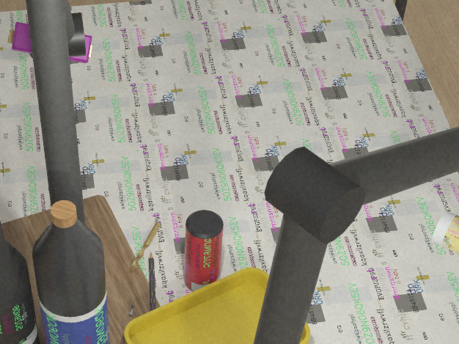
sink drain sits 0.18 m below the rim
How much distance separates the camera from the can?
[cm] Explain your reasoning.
Actual size ≈ 5.2 cm
Opposite edges: (184, 249), (221, 251)
Size in the image = √((221 - 184)² + (251 - 249)²) = 37 px
Focal length ≈ 1030 px
Depth = focal length · actual size / size in the image = 1030 · 5.2 / 37 = 144.8 cm
